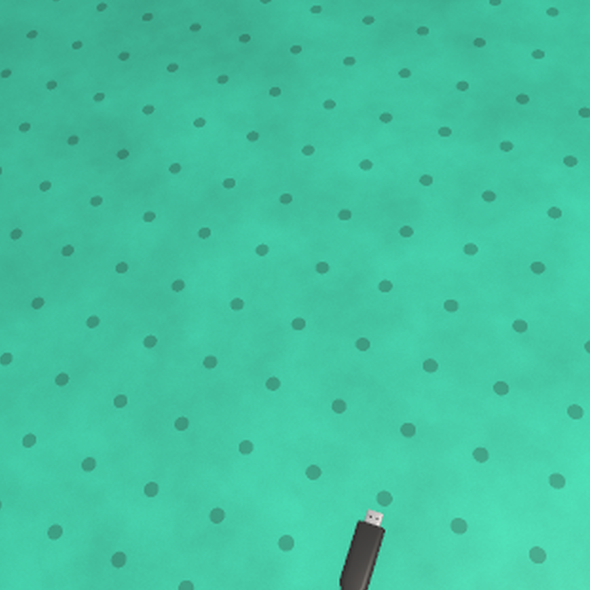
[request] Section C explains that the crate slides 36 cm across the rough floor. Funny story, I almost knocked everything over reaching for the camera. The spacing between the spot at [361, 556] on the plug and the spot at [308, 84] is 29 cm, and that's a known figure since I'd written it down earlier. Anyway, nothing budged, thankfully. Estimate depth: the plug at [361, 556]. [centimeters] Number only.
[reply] 32.6
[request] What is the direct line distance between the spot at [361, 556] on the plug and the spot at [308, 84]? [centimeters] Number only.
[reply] 29
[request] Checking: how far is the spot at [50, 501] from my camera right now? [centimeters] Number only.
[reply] 35.7
